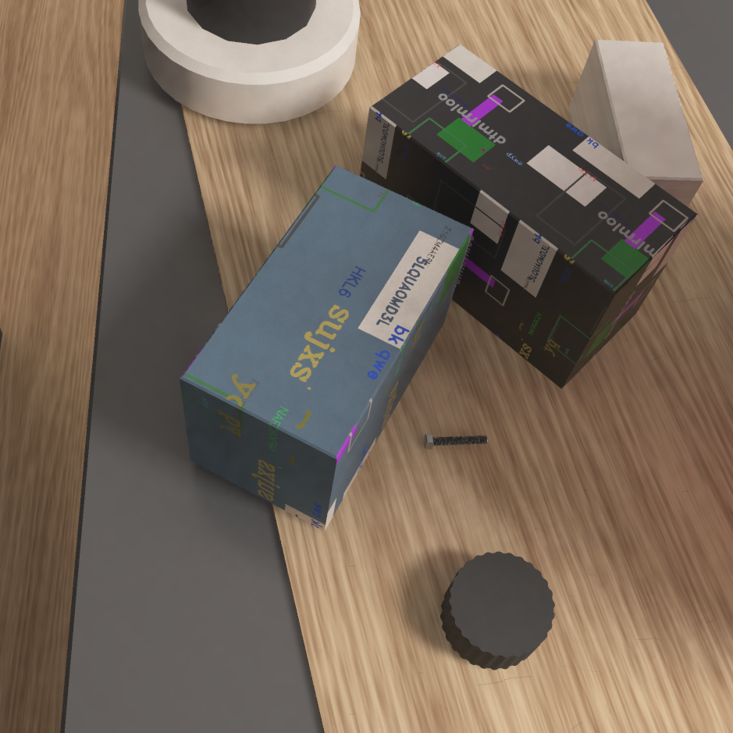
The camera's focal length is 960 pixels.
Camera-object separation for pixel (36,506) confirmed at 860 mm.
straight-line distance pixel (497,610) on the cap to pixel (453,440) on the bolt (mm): 65
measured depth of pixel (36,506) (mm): 860
